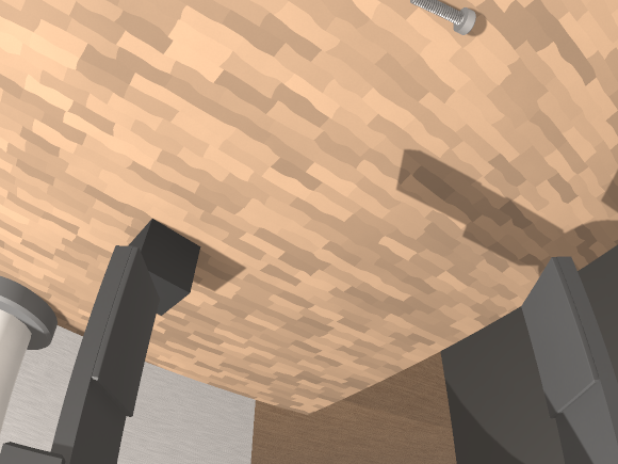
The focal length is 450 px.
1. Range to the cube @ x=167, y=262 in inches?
9.6 in
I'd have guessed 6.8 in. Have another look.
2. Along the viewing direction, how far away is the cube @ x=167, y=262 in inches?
9.6 in
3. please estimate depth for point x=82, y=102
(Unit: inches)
7.7 in
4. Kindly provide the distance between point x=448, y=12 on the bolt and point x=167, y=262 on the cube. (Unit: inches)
7.5 in
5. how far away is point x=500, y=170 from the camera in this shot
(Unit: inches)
8.7 in
